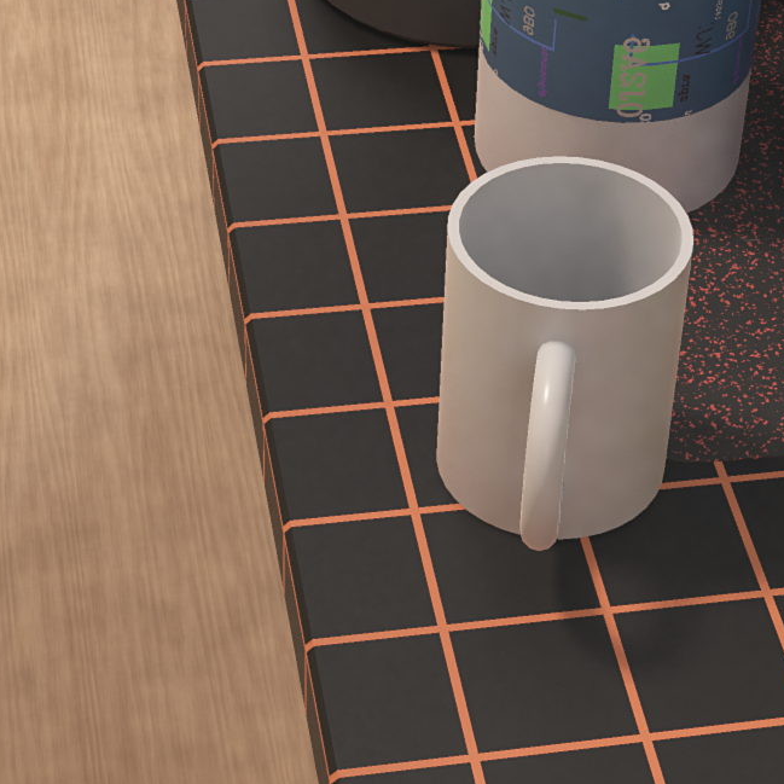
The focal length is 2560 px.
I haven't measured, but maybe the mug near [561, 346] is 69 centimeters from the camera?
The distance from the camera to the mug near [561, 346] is 65.8 centimeters.
